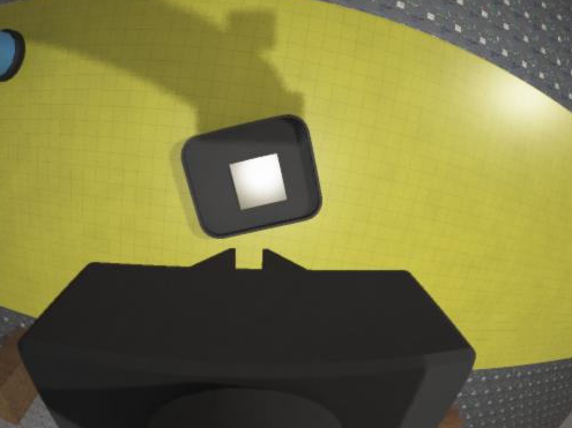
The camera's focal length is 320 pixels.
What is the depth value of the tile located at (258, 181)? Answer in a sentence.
The tile located at (258, 181) is at a depth of 42.9 centimetres.
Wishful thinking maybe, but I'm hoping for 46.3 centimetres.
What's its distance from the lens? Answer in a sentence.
Along the camera's viewing axis, the tile located at (258, 181) is 42.9 centimetres out.
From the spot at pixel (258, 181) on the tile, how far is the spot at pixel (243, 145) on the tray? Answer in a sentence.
From the spot at pixel (258, 181) on the tile to the spot at pixel (243, 145) on the tray it is 5.2 centimetres.
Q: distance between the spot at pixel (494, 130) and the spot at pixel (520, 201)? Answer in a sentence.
The spot at pixel (494, 130) and the spot at pixel (520, 201) are 14.6 centimetres apart.
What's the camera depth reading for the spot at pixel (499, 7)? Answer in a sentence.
The distance from the camera to the spot at pixel (499, 7) is 115.9 centimetres.
